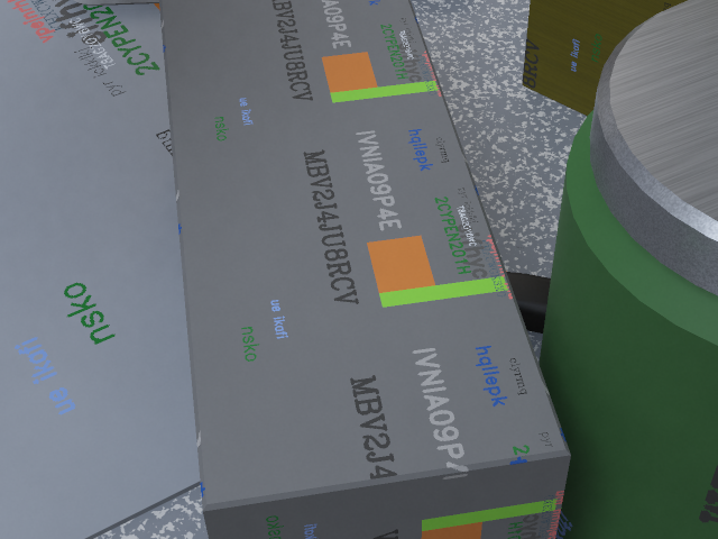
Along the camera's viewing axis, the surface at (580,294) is 21.9 cm out.
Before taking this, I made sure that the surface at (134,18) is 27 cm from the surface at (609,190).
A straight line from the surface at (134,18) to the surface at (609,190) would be 27 cm long.
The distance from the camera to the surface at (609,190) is 20.2 cm.
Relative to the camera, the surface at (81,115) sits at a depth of 39 cm.
